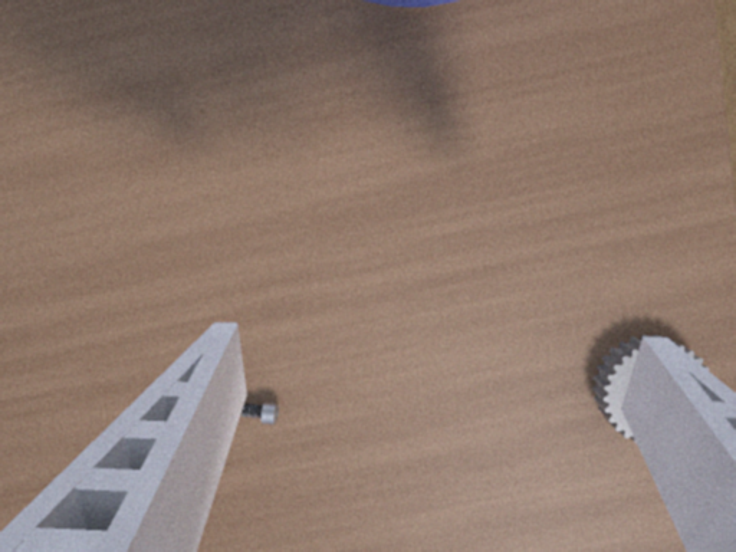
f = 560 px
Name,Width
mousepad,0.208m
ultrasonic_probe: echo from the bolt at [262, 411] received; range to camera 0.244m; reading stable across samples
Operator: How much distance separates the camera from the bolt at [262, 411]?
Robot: 0.244m.
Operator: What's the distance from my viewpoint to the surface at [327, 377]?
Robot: 0.251m.
